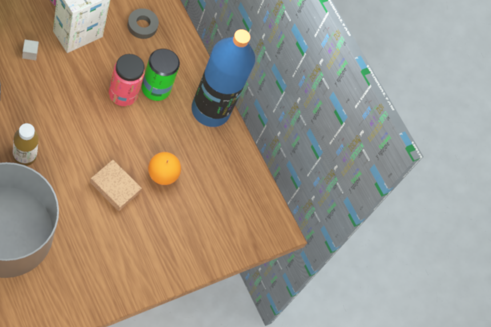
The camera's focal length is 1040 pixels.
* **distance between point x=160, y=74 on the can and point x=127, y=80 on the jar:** 0.07 meters
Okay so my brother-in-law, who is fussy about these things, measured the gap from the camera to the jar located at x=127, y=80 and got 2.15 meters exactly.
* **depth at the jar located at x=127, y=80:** 2.15 meters
